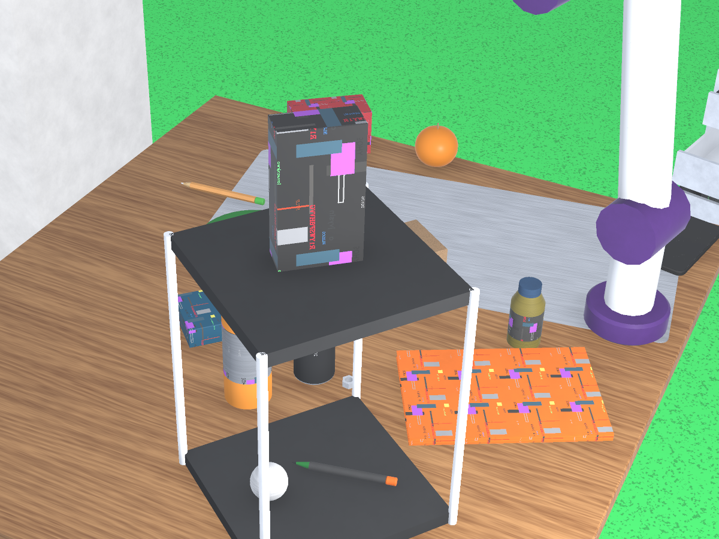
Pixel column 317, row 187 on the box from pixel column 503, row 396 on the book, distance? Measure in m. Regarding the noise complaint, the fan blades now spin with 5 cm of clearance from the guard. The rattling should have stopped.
It's about 0.5 m.

